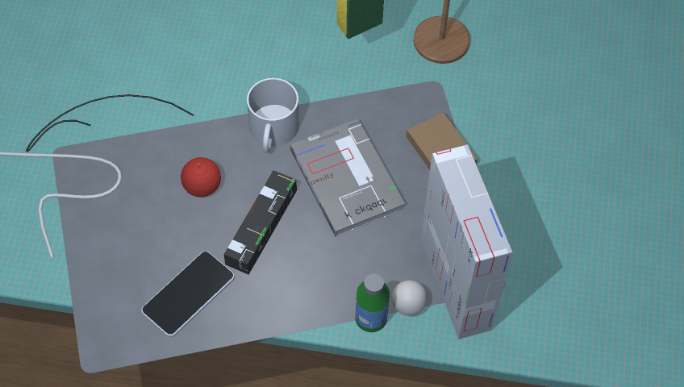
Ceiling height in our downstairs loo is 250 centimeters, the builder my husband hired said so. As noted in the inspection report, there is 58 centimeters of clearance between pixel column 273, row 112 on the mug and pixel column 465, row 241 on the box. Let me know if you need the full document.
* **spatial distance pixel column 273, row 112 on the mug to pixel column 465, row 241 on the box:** 58 centimeters
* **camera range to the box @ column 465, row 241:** 199 centimeters
